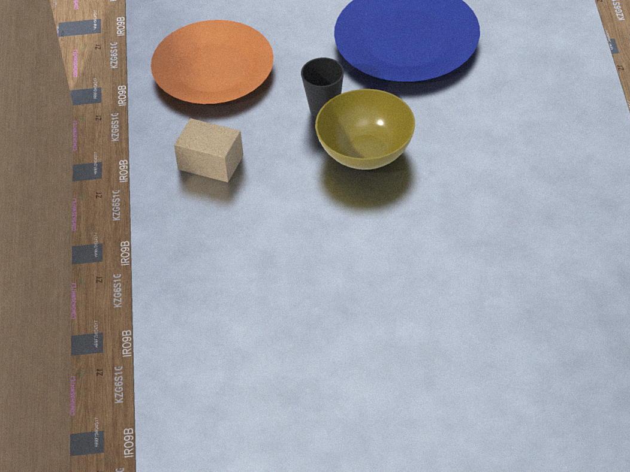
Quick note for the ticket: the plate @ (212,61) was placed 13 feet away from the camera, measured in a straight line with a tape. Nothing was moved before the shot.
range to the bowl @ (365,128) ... 12.4 feet.
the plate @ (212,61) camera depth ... 13 feet.
